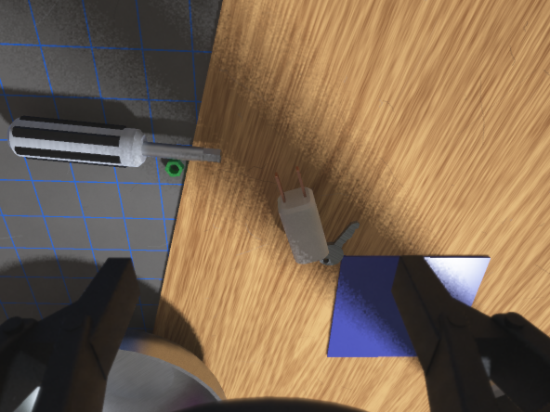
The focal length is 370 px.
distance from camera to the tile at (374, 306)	11 in
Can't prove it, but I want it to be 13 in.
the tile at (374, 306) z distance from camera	11 in
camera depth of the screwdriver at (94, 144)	8 in
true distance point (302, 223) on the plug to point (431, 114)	4 in
